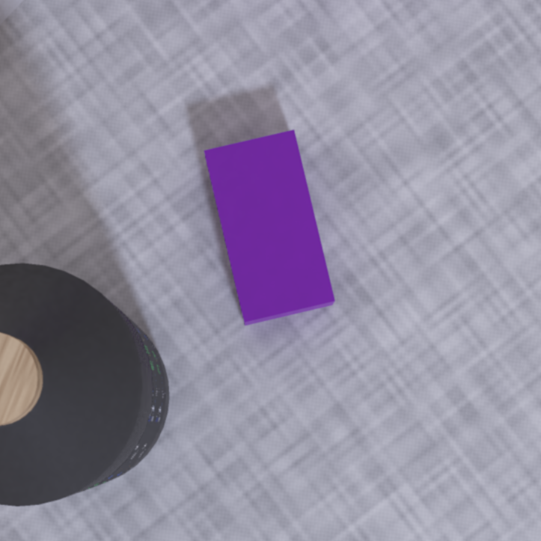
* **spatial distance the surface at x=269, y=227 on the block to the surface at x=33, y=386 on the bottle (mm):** 302
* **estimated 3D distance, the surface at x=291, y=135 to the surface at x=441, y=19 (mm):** 102
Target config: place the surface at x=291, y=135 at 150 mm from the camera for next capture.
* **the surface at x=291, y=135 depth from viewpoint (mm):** 898
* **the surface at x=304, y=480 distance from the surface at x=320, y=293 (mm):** 94
